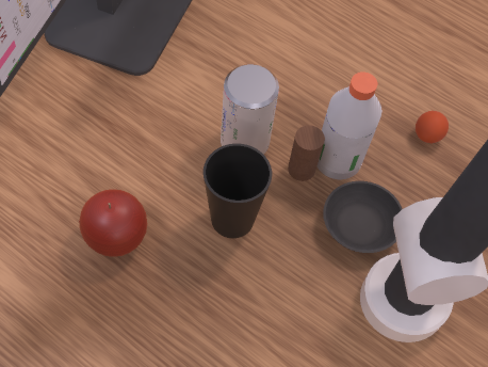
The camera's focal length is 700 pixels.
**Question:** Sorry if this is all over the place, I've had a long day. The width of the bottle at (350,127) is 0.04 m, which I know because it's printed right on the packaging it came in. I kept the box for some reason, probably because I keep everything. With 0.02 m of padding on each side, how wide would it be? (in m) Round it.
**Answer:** 0.08

